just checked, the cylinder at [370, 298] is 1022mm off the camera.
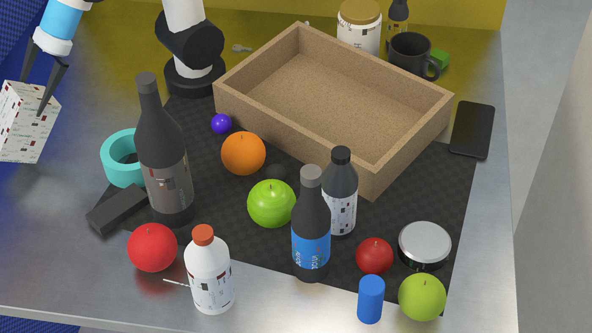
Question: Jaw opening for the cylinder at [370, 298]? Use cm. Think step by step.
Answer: Depth = 102.2 cm, as given
Edges: (357, 298), (383, 300)
Apparent size = √((383 − 357)² + (300 − 298)²) = 26 px
Focal length ≈ 700 px
Real size = depth × apparent size / focal length = 102.2 × 26 / 700 = 3.8 cm
